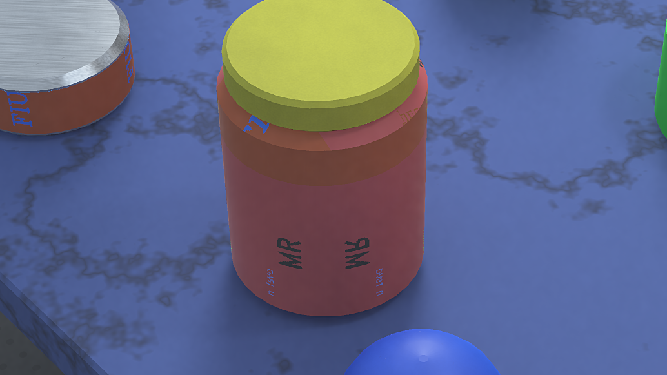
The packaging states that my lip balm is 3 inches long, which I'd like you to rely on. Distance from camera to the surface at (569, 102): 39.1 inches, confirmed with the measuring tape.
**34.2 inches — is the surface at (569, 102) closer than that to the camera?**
no

